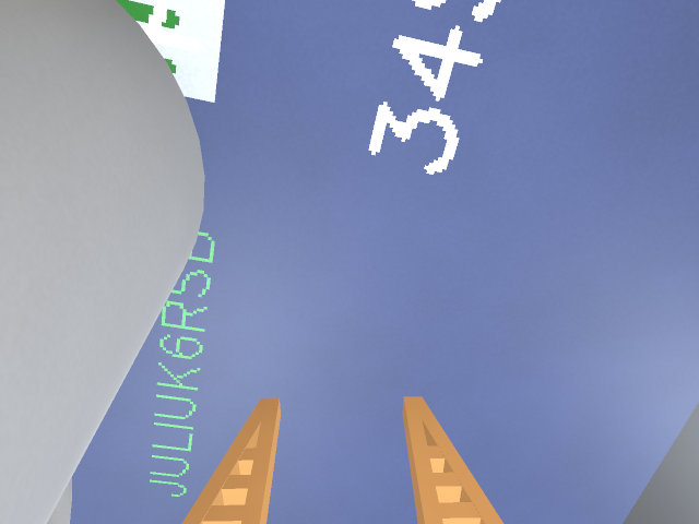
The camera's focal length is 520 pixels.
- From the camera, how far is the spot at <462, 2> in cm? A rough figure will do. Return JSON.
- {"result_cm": 10}
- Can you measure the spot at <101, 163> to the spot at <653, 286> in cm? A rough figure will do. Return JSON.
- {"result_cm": 12}
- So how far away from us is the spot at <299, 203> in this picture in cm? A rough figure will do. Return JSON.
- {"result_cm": 11}
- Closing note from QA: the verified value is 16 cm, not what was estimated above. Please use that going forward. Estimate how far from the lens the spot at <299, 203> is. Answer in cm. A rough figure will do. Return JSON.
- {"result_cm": 16}
